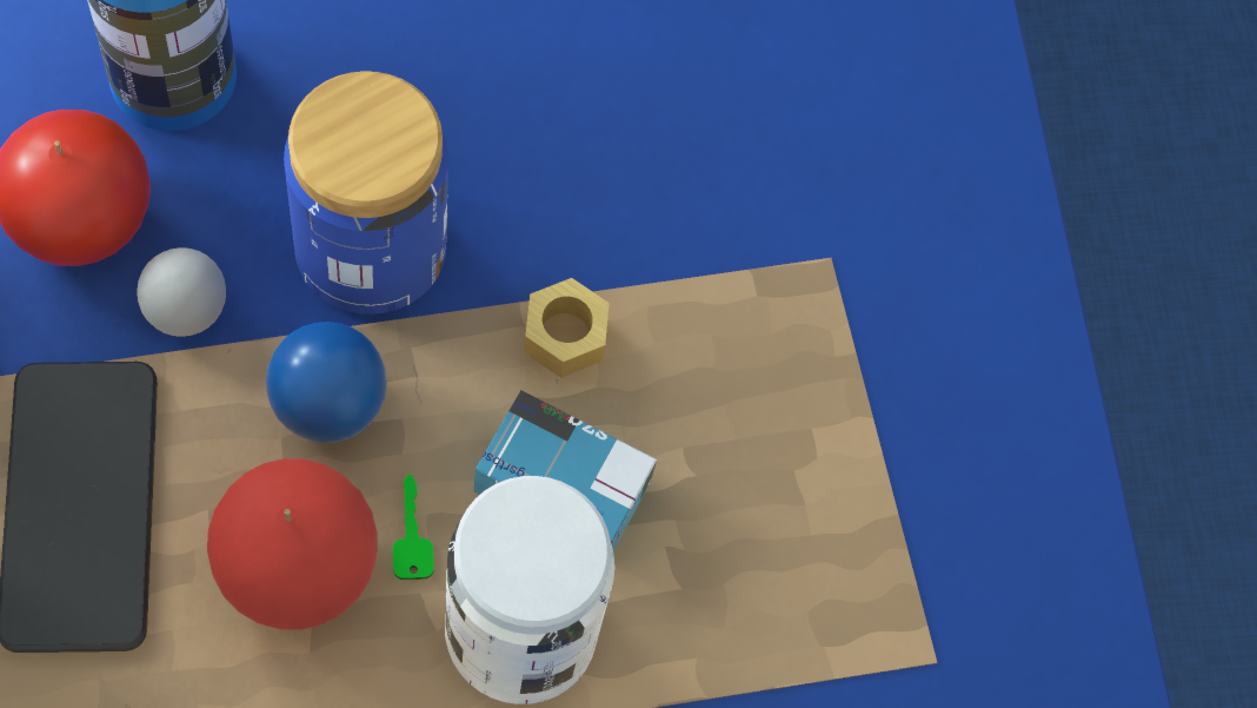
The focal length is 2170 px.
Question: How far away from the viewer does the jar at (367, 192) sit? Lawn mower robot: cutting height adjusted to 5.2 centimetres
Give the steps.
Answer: Real size ≈ 7.2 cm
Edge pixels: (287, 192), (446, 192)
Size in the image = 446 - 287 = 159 px
Depth = focal length * real size / size in the image = 2170 * 7.2 / 159 = 98.3 cm
